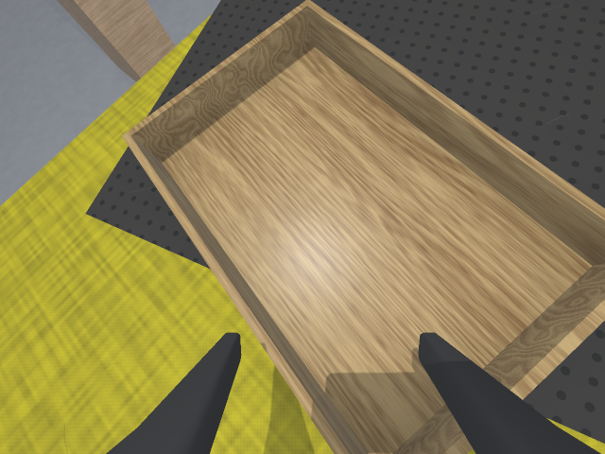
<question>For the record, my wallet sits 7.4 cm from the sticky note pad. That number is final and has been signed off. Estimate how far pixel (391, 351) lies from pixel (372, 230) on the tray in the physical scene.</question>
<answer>~6.7 cm</answer>
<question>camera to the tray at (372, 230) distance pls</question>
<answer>I'd estimate 16.5 cm.</answer>
